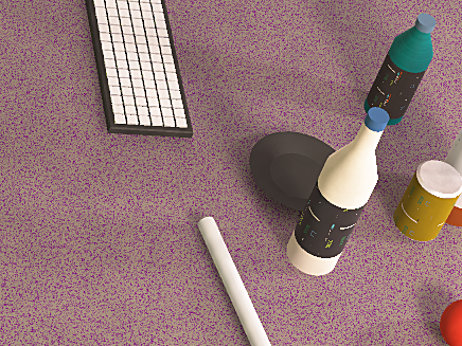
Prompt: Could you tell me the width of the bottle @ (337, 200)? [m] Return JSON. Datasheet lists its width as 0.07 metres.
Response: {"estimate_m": 0.07}

